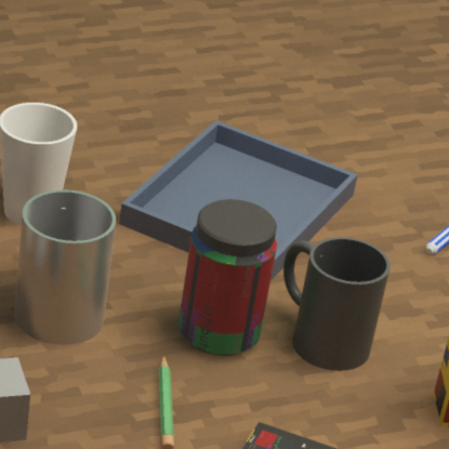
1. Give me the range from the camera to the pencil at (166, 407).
1.65 m
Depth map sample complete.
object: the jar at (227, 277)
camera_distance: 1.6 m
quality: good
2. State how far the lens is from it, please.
1.6 m
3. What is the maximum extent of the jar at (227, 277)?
0.13 m
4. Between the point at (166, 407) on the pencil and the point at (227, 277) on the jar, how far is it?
0.12 m
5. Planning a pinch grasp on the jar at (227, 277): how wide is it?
0.07 m
